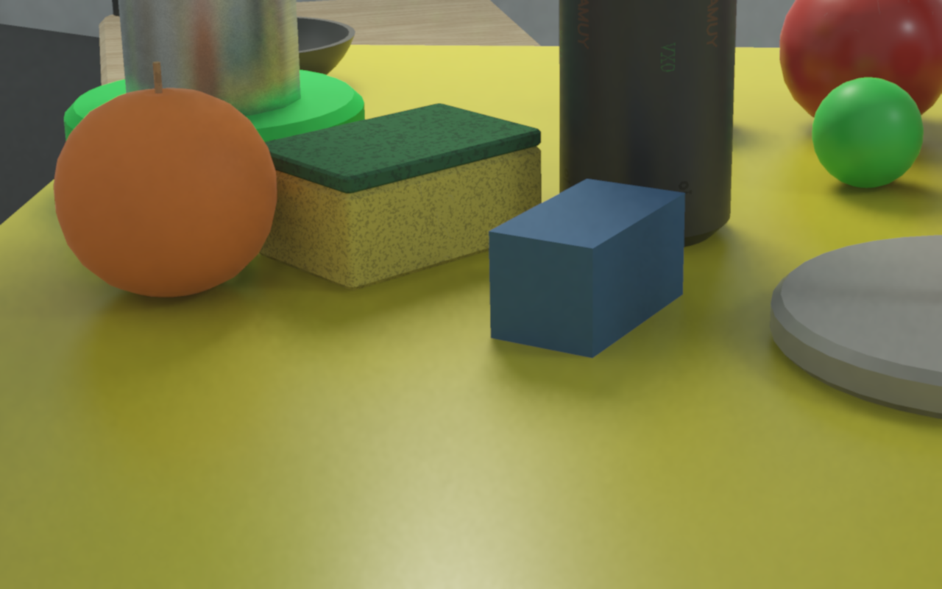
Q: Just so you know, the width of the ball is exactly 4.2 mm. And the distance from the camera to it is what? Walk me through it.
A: 4.2 mm can't be right, so I'll go by the picture.
Real span ≈ 4.2 cm
Endpoints: (812, 132), (923, 132)
Span in pixels = 923 - 812 = 111 px
Focal length ≈ 1860 px
Depth = focal length · real span / span in pixels = 1860 · 4.2 / 111 = 70.4 cm
